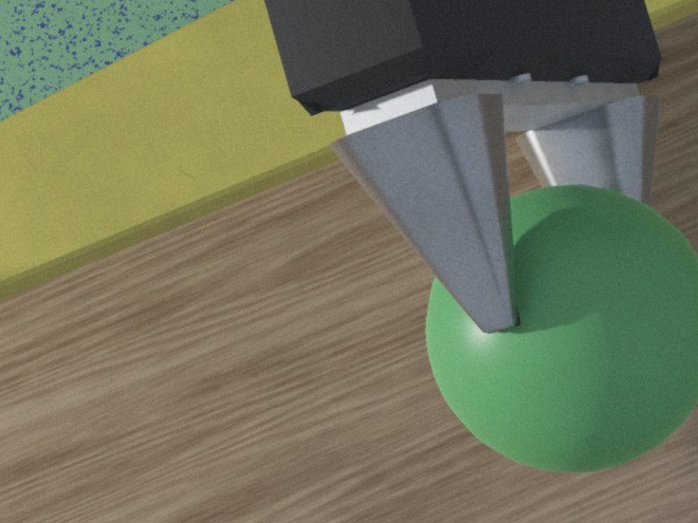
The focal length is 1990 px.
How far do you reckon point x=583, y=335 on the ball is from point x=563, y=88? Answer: about 7 centimetres
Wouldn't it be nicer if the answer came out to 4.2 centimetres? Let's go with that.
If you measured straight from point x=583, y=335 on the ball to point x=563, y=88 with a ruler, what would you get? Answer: about 7 centimetres
